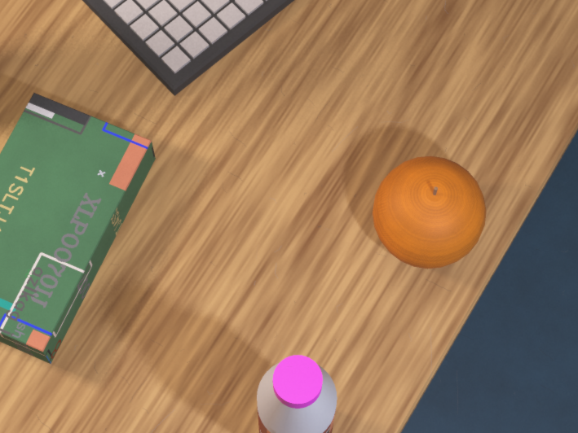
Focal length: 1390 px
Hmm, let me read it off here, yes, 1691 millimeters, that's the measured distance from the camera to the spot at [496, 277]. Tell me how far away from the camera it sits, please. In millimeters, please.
1691 millimeters.

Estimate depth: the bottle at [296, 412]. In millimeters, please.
859 millimeters.

